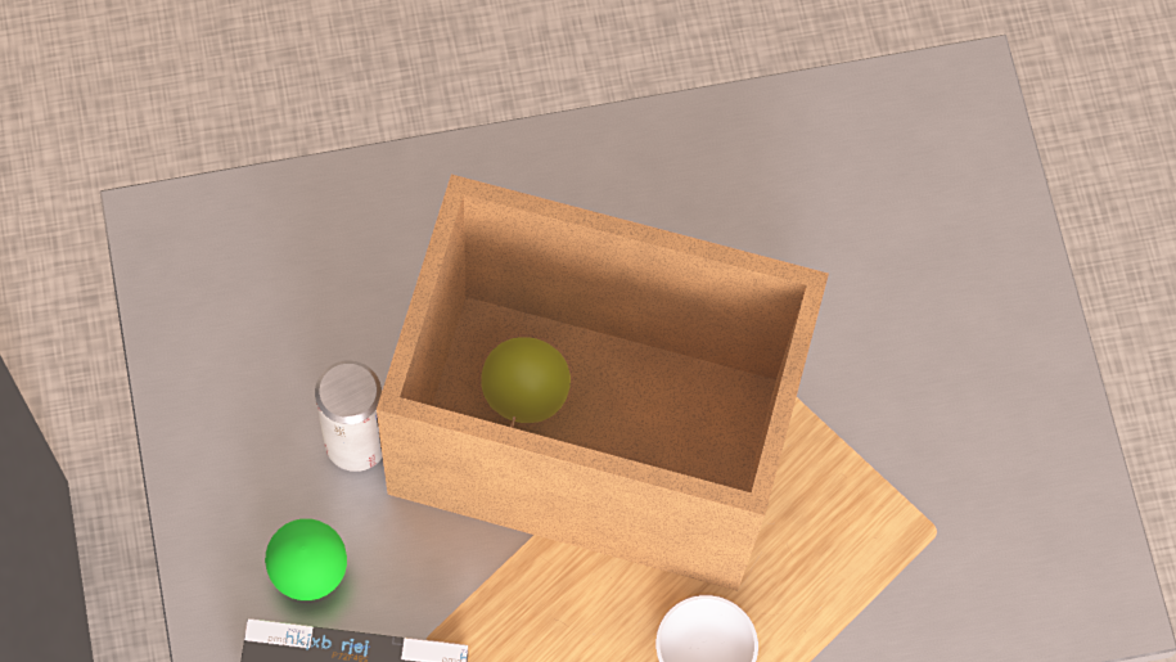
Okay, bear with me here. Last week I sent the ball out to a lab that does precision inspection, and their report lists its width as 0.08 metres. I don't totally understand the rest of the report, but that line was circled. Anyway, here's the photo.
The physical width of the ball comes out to 0.08 metres.
